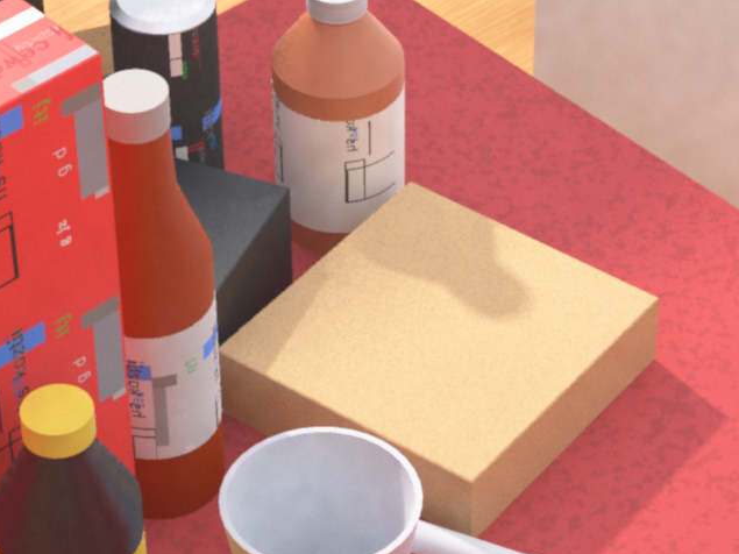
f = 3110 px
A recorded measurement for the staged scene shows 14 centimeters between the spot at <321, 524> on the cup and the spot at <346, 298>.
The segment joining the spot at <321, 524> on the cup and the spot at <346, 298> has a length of 14 centimeters.
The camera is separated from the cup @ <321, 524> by 139 centimeters.
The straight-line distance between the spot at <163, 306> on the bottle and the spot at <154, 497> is 12 centimeters.
